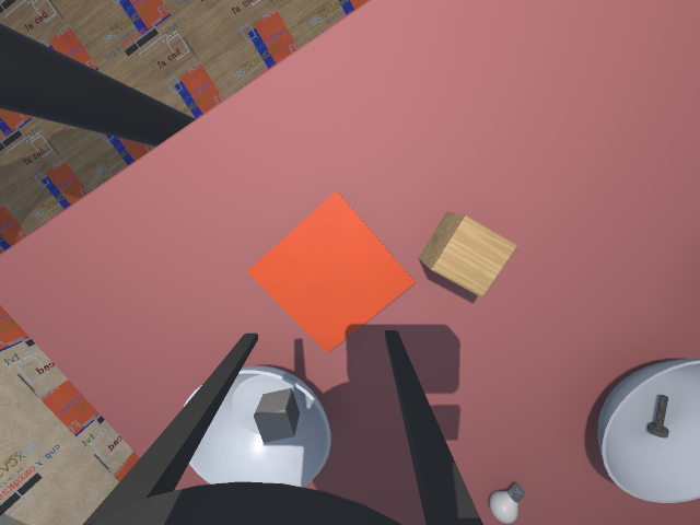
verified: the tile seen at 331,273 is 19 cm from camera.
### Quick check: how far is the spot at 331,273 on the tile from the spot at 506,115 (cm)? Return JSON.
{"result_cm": 14}

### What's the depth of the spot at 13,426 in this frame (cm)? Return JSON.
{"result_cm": 28}

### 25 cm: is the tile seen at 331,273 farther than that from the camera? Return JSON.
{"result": false}

